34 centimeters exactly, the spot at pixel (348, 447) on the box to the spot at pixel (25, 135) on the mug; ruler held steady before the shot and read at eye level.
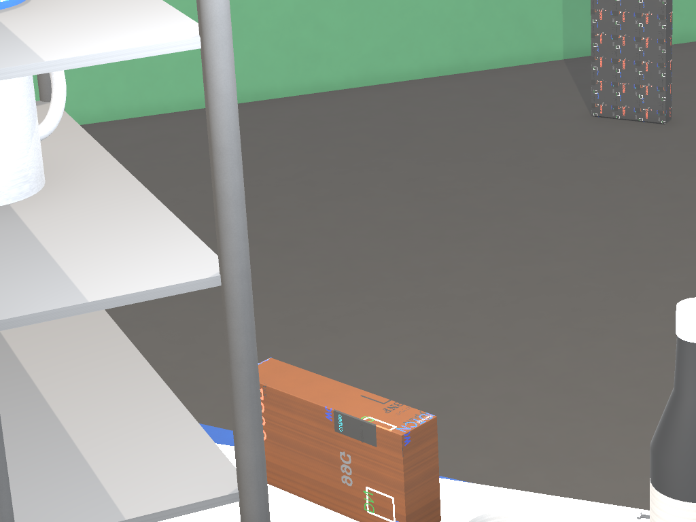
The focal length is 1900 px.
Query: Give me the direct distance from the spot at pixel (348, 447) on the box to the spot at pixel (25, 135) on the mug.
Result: 34 centimeters
